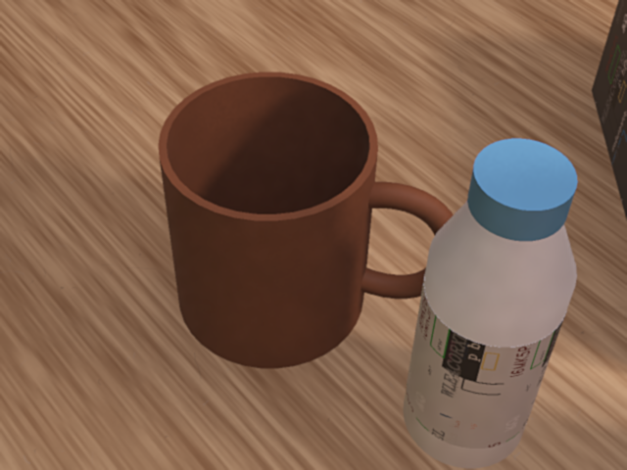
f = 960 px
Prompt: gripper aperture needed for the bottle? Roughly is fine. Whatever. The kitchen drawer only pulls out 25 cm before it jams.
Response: 5 cm wide.

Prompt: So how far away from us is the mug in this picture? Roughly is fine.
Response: That's 34 cm.

